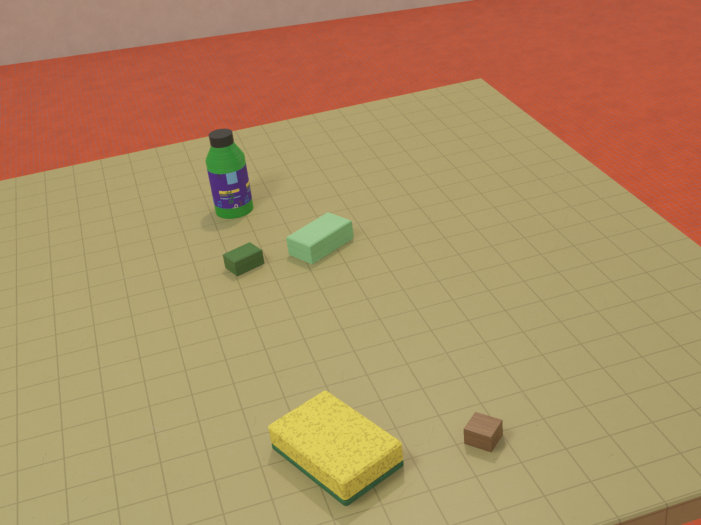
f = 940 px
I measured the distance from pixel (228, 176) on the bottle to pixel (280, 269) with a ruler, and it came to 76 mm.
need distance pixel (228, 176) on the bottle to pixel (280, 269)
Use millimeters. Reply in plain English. Going straight from pixel (228, 176) on the bottle to pixel (280, 269) covers 76 mm.
